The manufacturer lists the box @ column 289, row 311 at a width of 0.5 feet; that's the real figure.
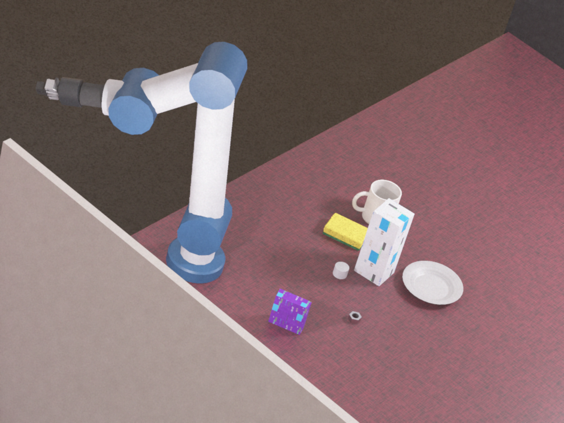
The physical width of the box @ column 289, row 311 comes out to 0.5 feet.
